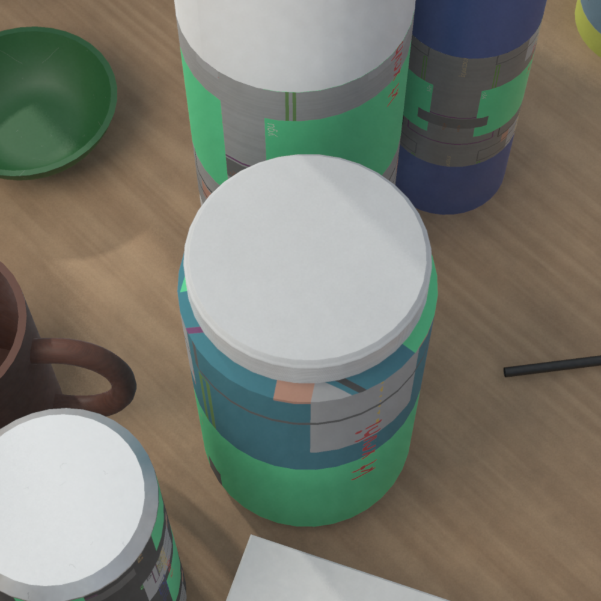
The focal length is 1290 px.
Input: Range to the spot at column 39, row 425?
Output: 16.8in.
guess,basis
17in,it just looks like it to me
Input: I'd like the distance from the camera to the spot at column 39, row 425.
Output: 16.8in.
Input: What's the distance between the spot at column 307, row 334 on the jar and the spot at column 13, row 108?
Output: 11.3in.
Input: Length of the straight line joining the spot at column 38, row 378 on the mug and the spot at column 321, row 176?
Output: 5.9in.
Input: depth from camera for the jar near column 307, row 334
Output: 16.1in.
